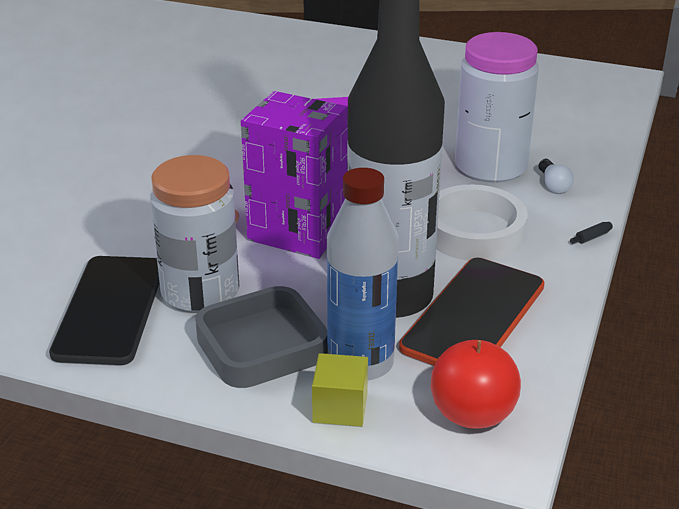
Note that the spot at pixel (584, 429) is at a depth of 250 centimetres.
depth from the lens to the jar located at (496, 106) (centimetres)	142
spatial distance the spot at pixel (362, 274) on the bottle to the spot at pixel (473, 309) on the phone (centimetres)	21
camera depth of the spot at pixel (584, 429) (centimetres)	250
